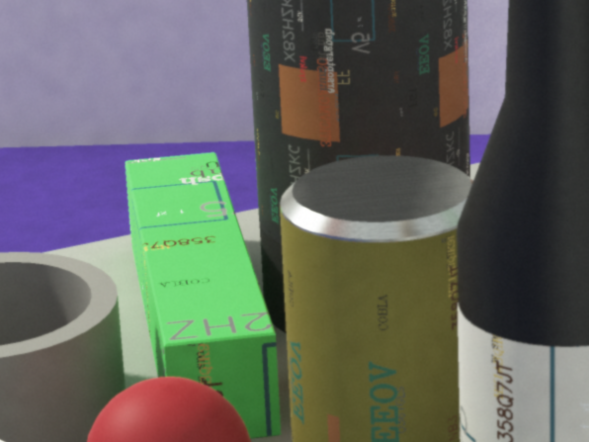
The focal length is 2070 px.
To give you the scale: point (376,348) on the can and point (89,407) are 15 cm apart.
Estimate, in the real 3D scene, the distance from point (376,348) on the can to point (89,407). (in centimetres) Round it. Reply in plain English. The stated value is 15 cm.
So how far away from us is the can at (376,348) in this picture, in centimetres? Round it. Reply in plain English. It's 65 cm away.
